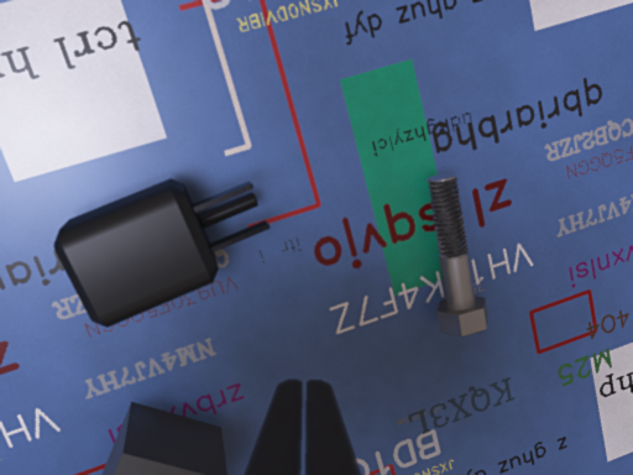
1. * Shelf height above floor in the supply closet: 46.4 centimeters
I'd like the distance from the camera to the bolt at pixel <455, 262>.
about 20.6 centimeters
